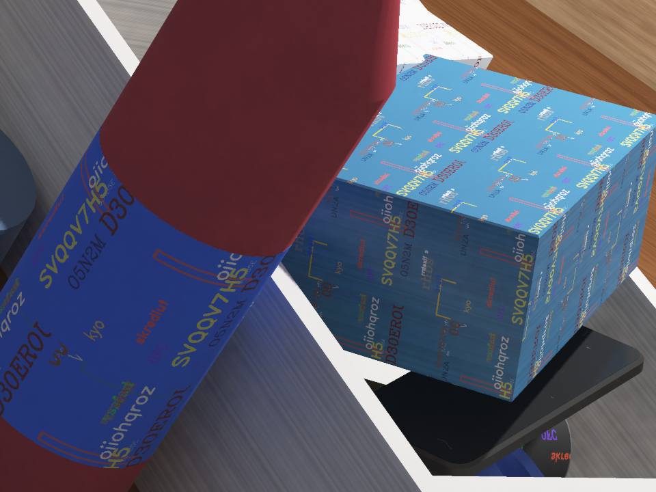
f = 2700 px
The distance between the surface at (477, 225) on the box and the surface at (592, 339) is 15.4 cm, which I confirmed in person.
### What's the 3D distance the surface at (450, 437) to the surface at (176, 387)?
about 13.9 cm

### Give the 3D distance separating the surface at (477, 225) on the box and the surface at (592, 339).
15.4 cm

